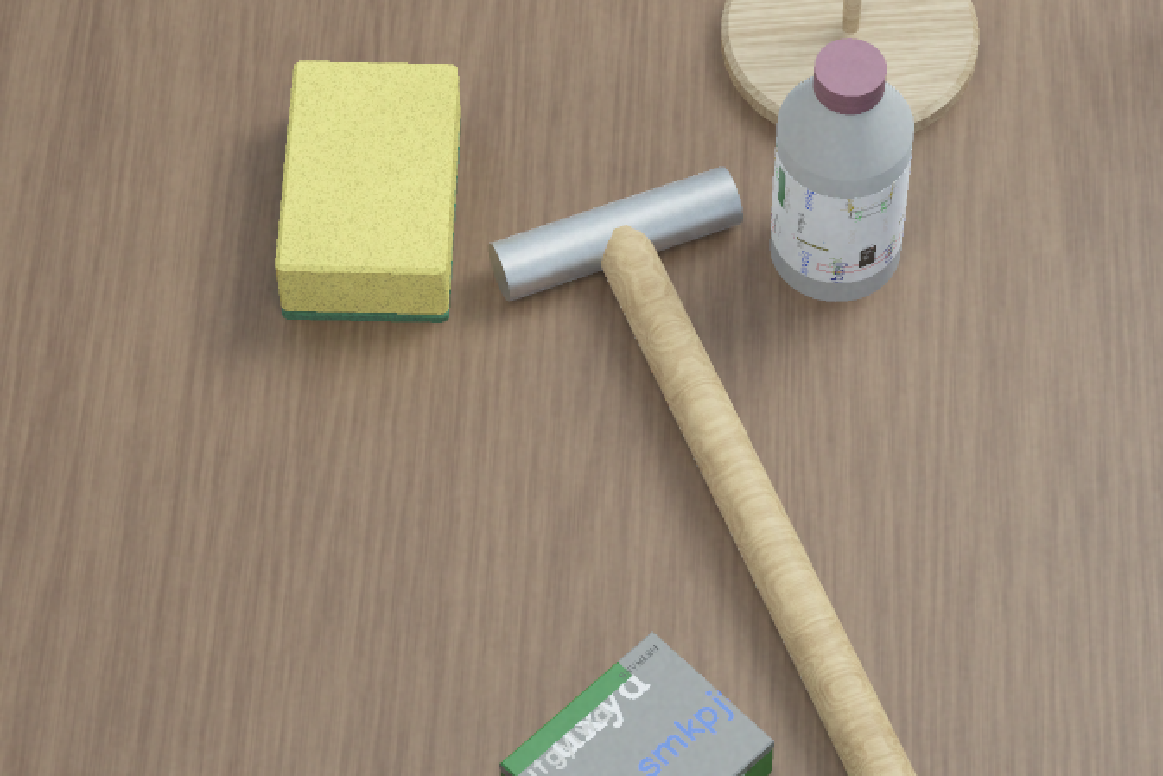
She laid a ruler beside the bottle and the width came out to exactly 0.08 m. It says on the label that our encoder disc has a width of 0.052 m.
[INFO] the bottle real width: 0.08 m.
